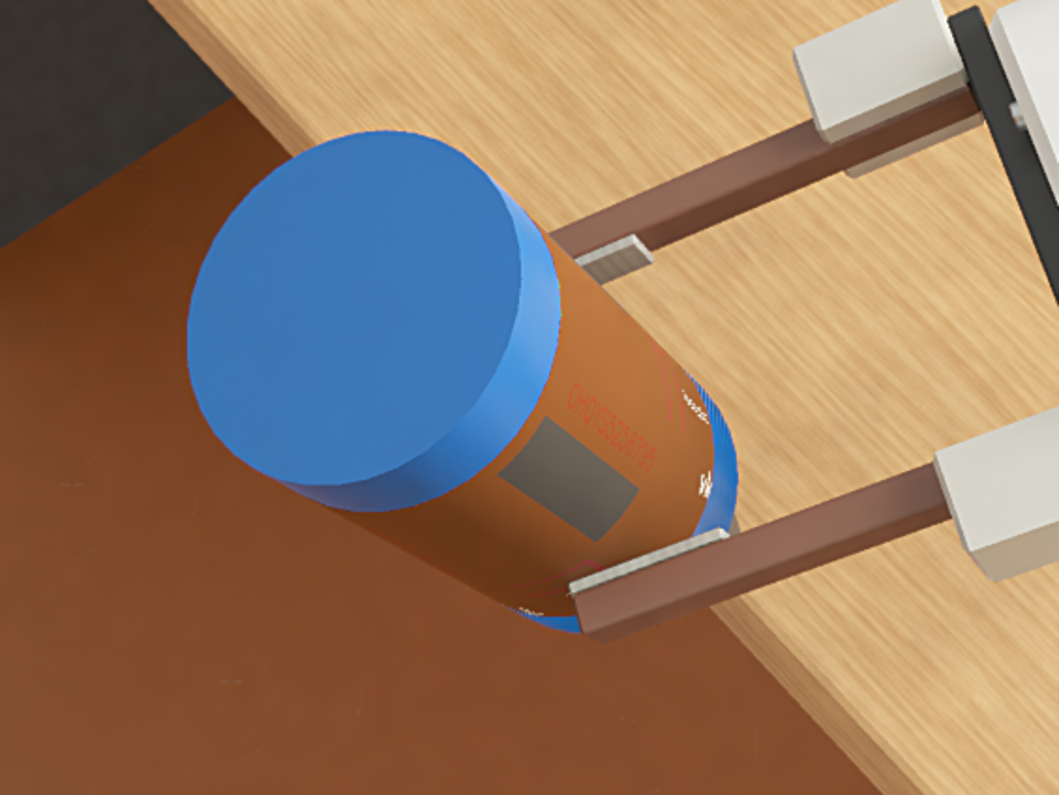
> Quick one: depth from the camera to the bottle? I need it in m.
0.292 m from the camera.
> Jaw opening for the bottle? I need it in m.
I'd say 0.055 m.
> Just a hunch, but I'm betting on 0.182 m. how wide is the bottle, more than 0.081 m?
Nope.
